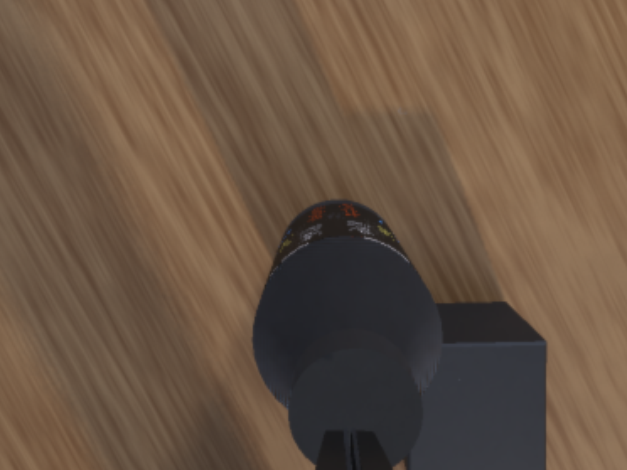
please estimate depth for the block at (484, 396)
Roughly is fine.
25 centimeters

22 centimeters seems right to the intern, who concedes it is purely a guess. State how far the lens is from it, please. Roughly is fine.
25 centimeters

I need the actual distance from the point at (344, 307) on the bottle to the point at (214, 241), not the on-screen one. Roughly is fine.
14 centimeters

